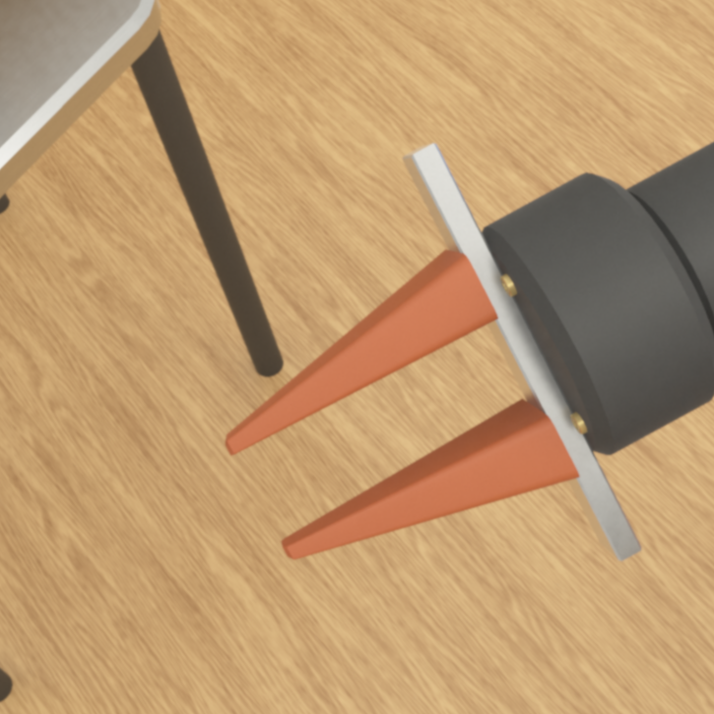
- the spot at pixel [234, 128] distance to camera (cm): 143
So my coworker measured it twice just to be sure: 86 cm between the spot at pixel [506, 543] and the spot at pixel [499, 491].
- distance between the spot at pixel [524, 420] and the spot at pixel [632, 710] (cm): 82
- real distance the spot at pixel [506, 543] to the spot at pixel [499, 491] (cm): 86
